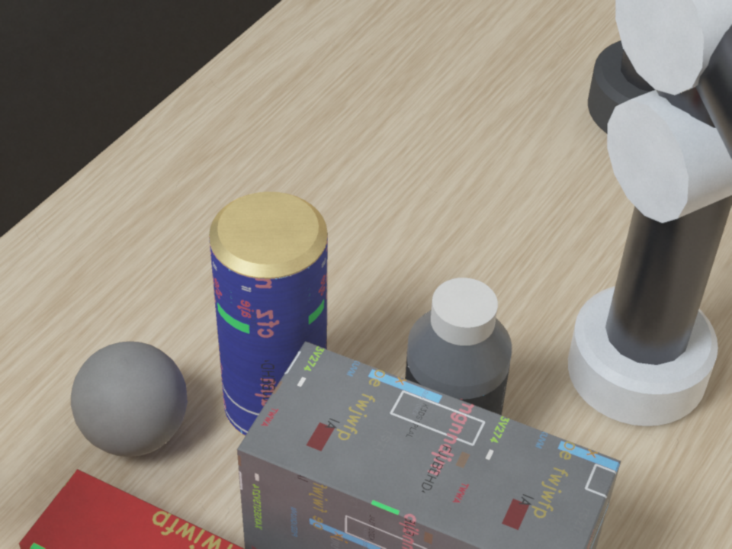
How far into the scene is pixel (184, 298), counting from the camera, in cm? 76 centimeters
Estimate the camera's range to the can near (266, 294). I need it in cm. 60.7 centimeters
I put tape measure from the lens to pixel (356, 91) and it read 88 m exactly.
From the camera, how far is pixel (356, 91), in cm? It looks closer to 88 centimeters, so I'd double-check that 88 m.
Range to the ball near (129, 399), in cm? 65.1 centimeters
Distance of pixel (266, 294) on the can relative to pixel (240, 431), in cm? 11.3 centimeters
